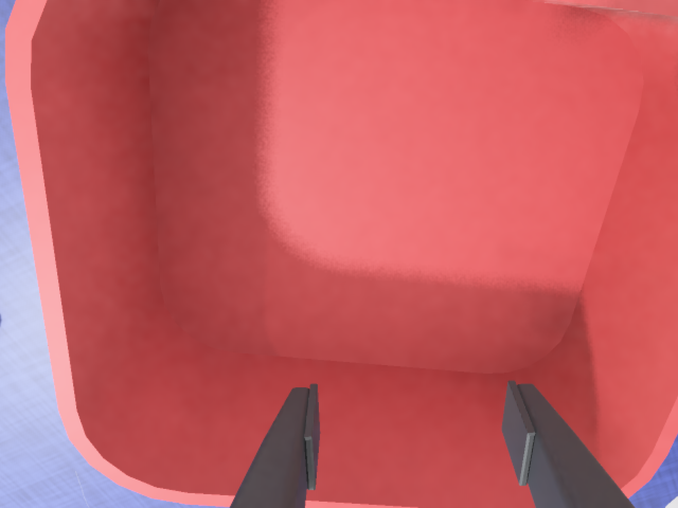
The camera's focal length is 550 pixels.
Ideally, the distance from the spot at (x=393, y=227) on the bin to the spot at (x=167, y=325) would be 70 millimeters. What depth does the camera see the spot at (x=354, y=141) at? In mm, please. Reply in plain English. Looks like 192 millimeters.
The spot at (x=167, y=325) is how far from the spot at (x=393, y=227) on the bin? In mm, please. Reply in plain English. I'd say 96 millimeters.
